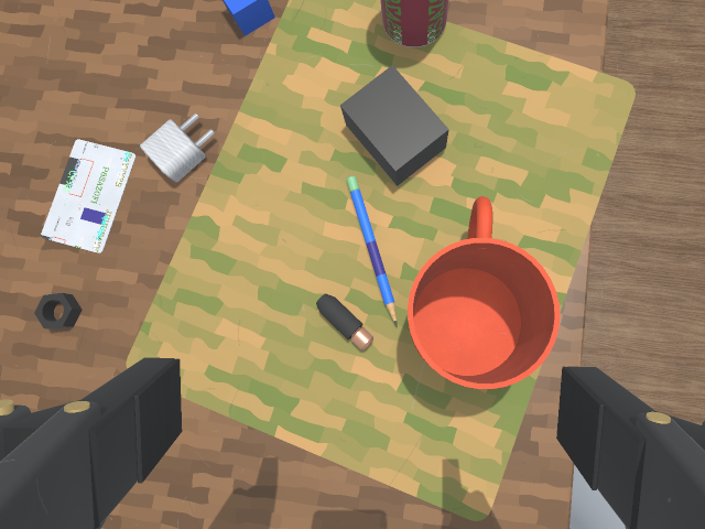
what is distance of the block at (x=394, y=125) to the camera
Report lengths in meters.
0.401
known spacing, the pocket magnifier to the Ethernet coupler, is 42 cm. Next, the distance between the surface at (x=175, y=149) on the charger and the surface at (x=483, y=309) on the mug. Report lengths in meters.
0.264
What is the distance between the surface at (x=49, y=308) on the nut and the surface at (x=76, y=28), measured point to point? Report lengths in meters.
0.241
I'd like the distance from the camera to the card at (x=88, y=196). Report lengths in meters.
0.459
